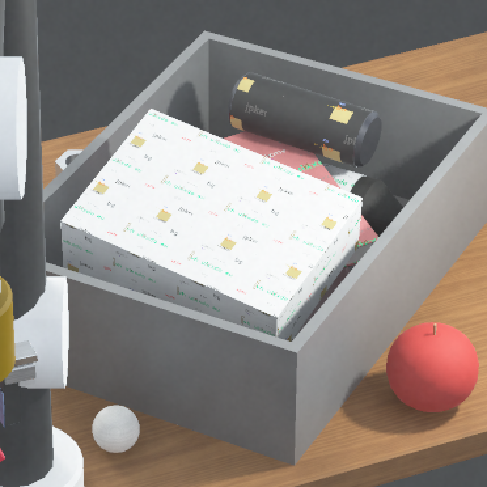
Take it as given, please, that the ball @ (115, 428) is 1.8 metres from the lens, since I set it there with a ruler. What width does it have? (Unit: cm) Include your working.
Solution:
Distance ≈ 180.0 cm (from the question)
Edge pixels: (99, 412), (131, 444)
Apparent size = √((131 − 99)² + (444 − 412)²) = 45 px
Focal length ≈ 2700 px
Real size = distance × apparent size / focal length = 180.0 × 45 / 2700 = 3.0 cm
